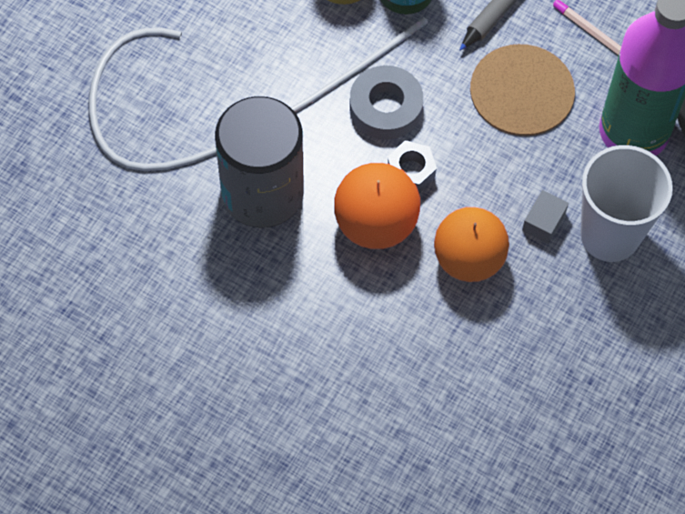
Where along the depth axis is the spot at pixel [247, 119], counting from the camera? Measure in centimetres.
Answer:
about 143cm
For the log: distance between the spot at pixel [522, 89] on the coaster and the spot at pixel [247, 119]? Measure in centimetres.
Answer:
about 28cm
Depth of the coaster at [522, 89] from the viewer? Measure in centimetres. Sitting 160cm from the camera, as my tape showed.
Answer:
160cm
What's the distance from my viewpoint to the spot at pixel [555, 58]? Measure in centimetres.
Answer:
about 161cm
